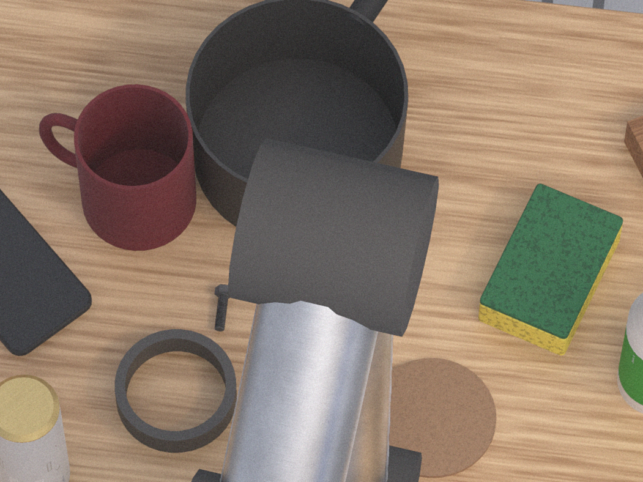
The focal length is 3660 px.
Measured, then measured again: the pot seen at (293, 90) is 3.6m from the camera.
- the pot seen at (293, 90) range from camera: 3.6m
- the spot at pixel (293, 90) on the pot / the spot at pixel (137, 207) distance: 0.24m
